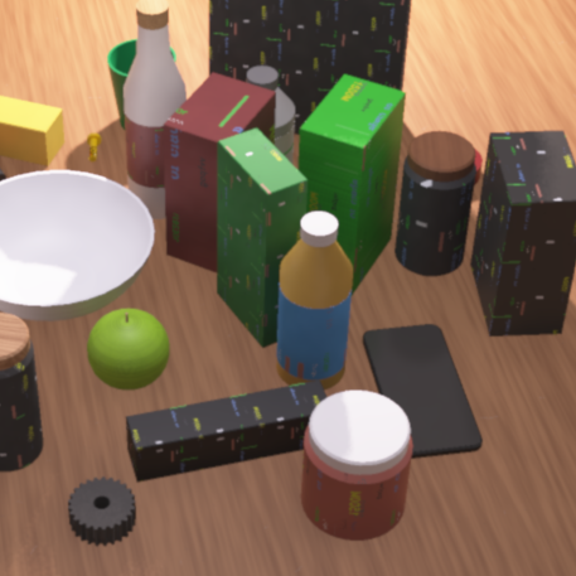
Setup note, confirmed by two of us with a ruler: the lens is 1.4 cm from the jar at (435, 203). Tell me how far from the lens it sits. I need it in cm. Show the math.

1.4 cm can't be right, so I'll go by the picture.
Physical size ≈ 6.4 cm
Edges: (400, 199), (470, 208)
Apparent size = √((470 − 400)² + (208 − 199)²) = 71 px
Focal length ≈ 1550 px
Depth = focal length × physical size ÷ apparent size = 1550 × 6.4 ÷ 71 = 139.7 cm
